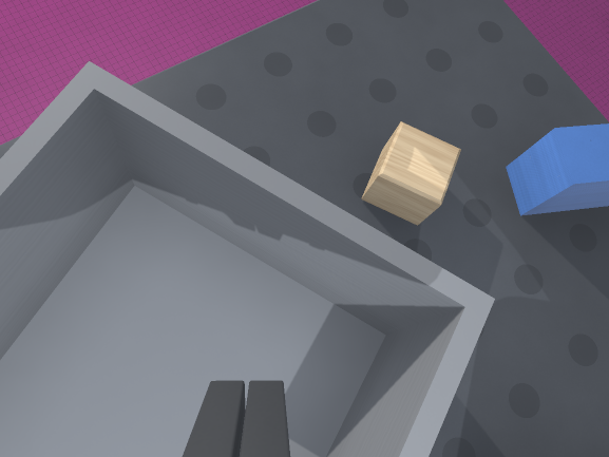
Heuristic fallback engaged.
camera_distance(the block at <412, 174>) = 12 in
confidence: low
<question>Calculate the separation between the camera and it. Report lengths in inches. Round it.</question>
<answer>approximately 9 in</answer>
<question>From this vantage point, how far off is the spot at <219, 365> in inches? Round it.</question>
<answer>approximately 9 in</answer>
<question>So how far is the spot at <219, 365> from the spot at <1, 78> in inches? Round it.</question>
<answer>approximately 44 in</answer>
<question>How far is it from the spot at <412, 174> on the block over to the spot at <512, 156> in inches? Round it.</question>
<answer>approximately 3 in</answer>
